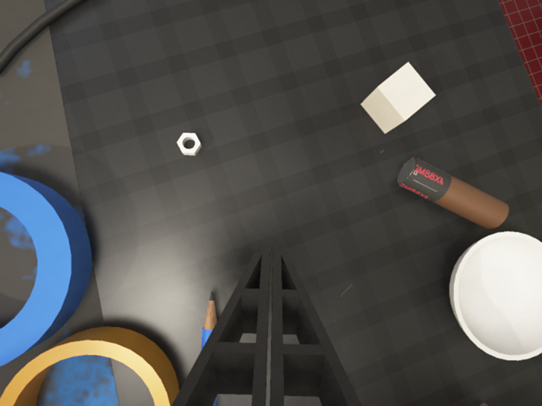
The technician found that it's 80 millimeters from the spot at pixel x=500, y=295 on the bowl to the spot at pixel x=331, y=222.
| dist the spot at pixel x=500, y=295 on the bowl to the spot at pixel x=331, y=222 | 80 millimeters |
